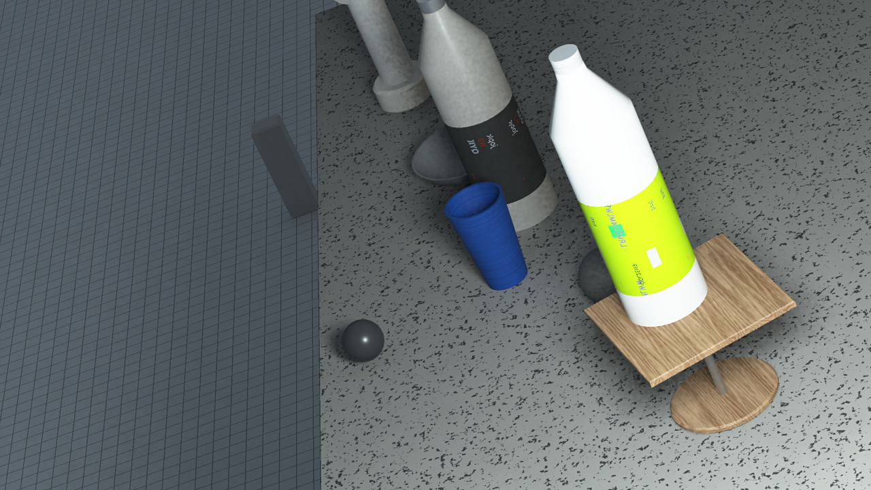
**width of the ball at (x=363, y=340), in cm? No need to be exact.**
About 5 cm

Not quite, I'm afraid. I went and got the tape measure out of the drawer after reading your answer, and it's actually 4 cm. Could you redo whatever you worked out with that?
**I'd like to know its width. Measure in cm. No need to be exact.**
4 cm

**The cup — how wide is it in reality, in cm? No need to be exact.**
About 5 cm

